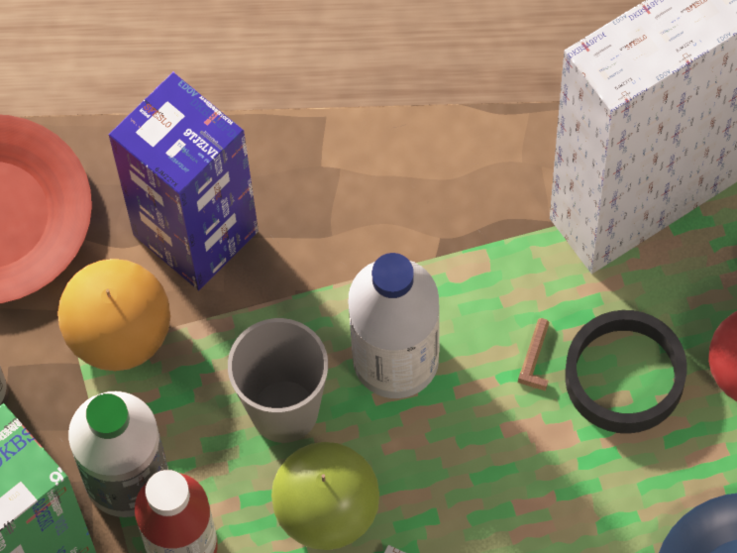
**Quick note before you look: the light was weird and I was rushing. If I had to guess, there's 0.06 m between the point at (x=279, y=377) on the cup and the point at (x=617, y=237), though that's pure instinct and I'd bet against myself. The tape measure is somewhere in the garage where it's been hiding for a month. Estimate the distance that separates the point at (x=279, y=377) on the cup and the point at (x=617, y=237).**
~0.28 m.

